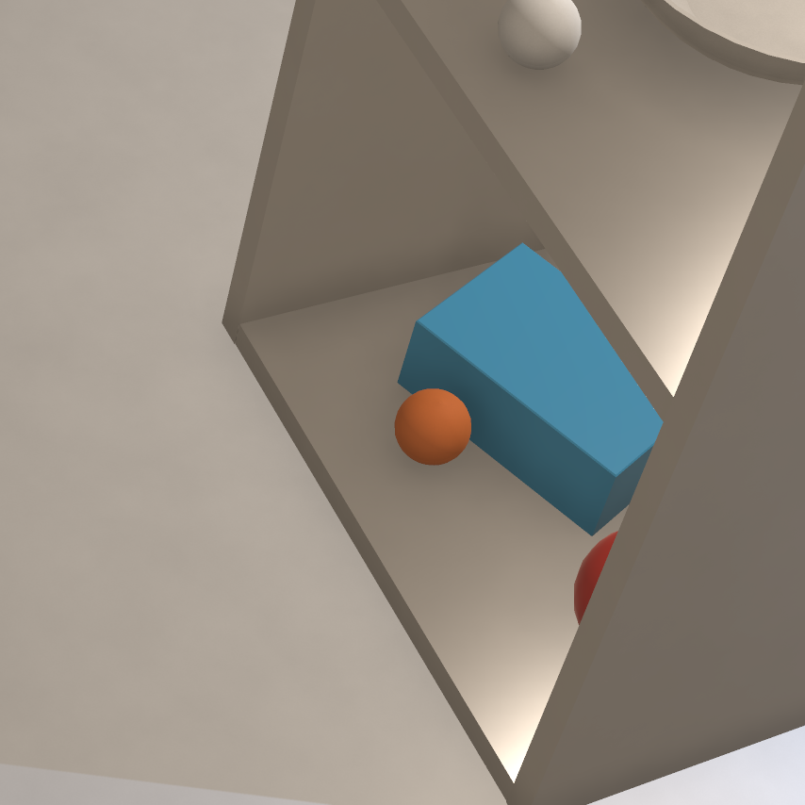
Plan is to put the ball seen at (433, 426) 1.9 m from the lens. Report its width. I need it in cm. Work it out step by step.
Distance from the camera ≈ 158.7 cm
Opposite edges: (395, 427), (470, 427)
Size in pixels = 470 - 395 = 75 px
Focal length ≈ 2870 px
Actual size = distance from the camera · size in pixels / focal length = 158.7 · 75 / 2870 = 4.1 cm
